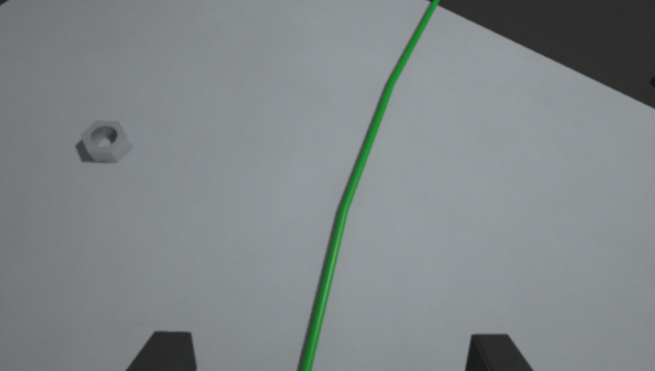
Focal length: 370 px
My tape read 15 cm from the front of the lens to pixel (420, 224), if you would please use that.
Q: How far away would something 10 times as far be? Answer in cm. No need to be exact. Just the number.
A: 150
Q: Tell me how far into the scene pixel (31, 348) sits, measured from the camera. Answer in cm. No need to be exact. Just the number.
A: 11
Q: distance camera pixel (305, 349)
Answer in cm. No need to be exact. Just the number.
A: 12
